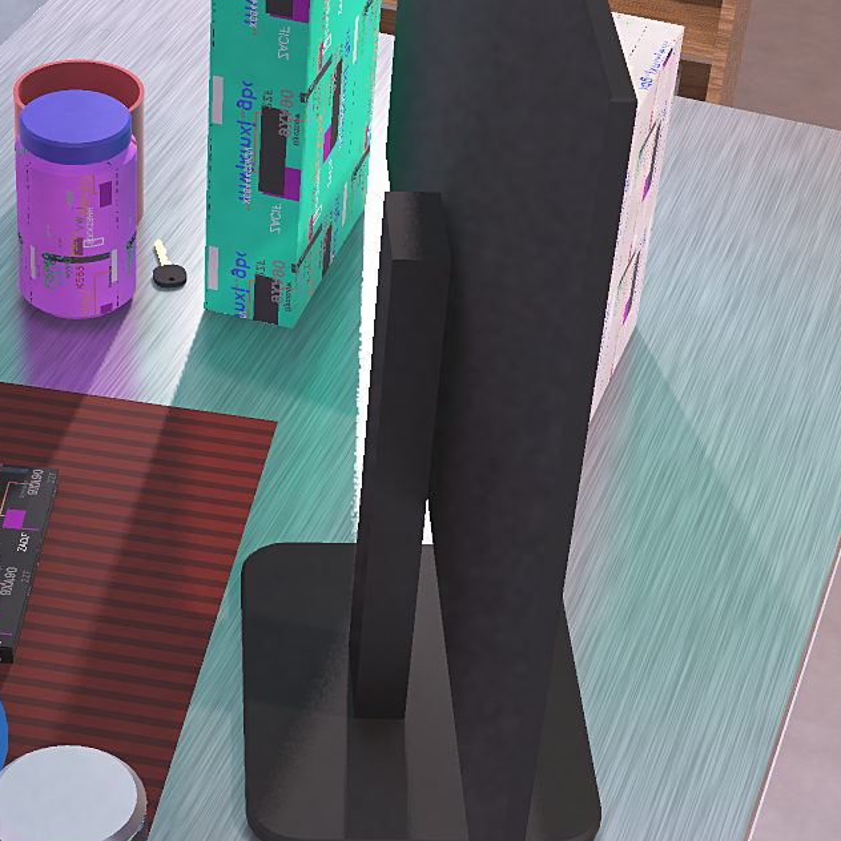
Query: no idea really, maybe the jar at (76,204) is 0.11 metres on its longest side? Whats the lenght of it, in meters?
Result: 0.14
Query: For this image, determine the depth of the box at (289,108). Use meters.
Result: 1.35
